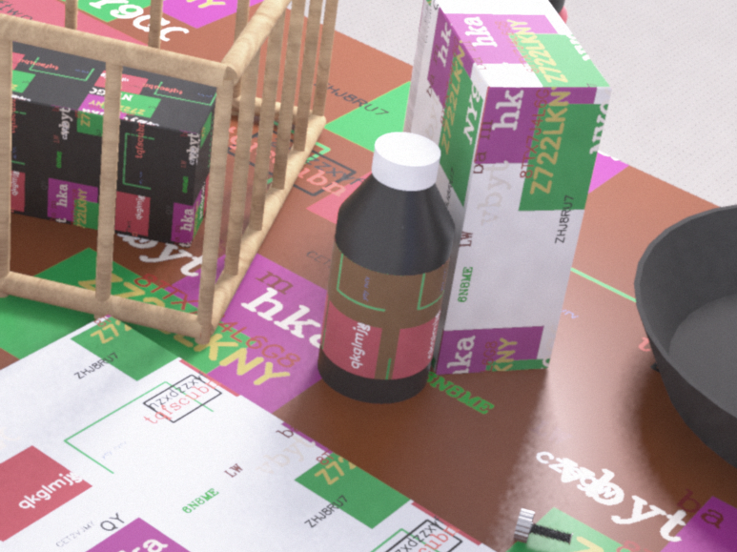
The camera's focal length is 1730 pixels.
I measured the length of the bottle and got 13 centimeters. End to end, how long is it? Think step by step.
True size = 13.0 cm (from the question)
No estimate is needed, so the answer is 13.0 cm.
